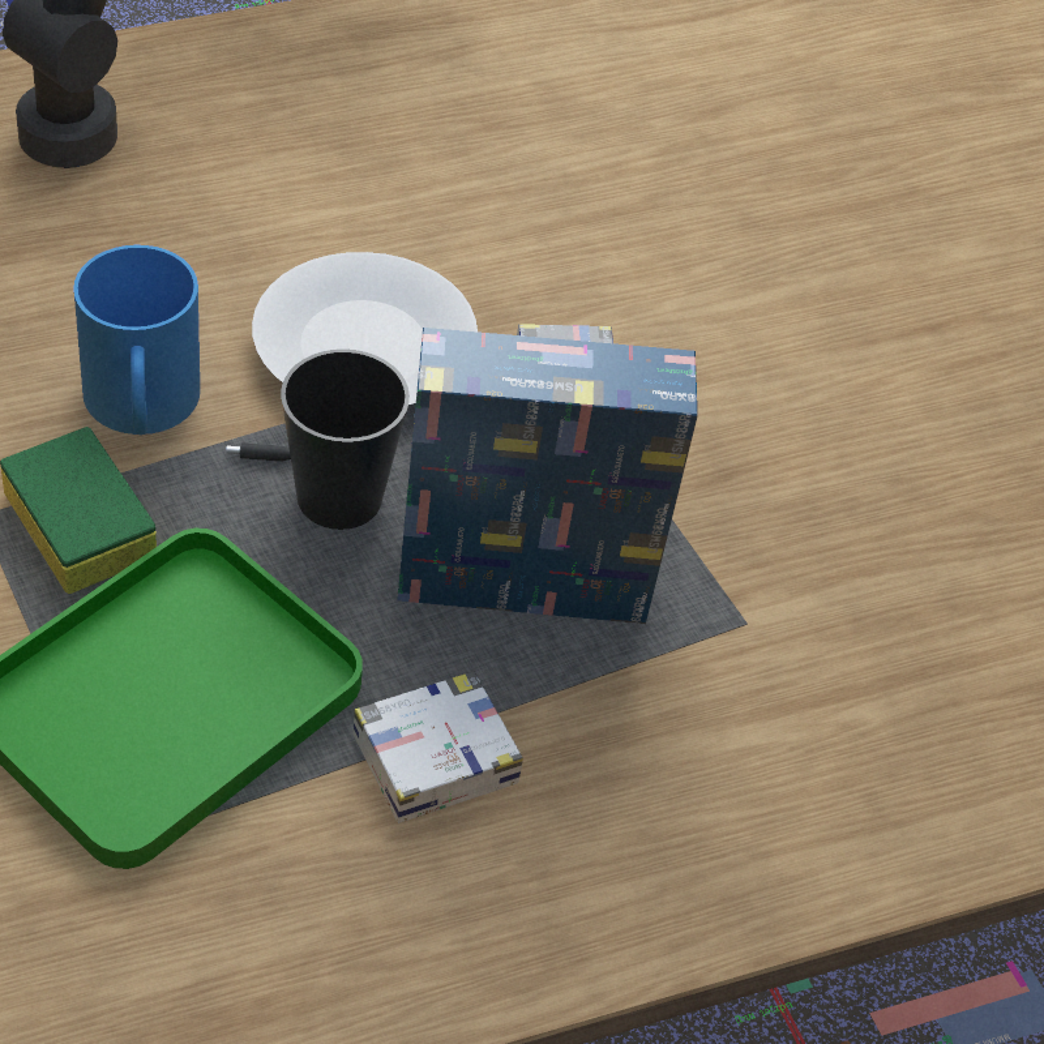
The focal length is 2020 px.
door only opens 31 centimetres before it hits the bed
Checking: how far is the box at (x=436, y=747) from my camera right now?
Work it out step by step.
Actual size ~ 8.9 cm
Edges: (371, 768), (502, 723)
Size in the image = sqrt((502 - 371)**2 + (768 - 723)**2) = 139 px
Distance = focal length * actual size / size in the image = 2020 * 8.9 / 139 = 129.3 cm
